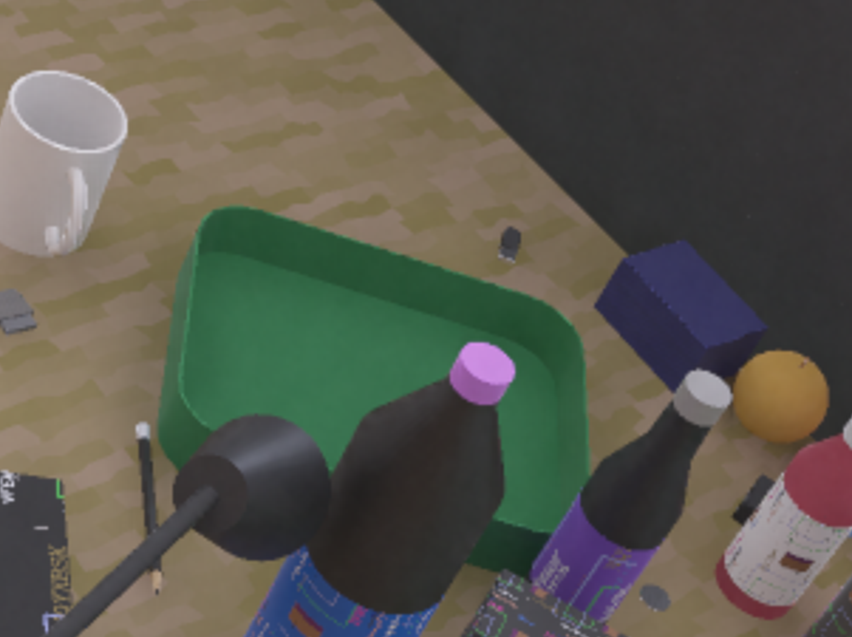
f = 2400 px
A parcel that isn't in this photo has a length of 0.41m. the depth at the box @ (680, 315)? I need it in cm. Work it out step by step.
Real span ≈ 12.4 cm
Endpoints: (624, 259), (735, 375)
Span in the image = √((735 - 624)² + (375 - 259)²) = 161 px
Distance = focal length · real span / span in the image = 2400 · 12.4 / 161 = 184.8 cm
